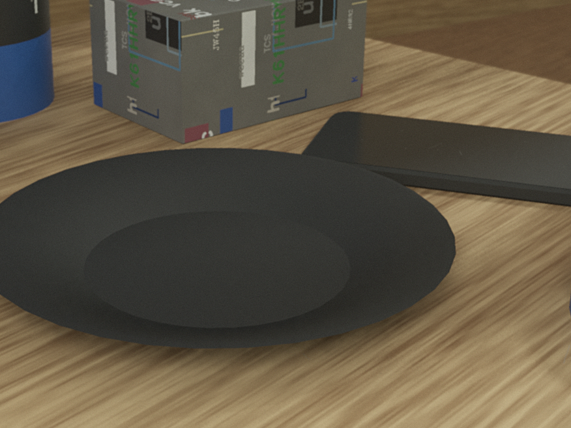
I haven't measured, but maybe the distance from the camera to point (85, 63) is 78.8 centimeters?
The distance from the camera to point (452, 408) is 37.3 centimeters.
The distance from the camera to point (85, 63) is 71.3 centimeters.
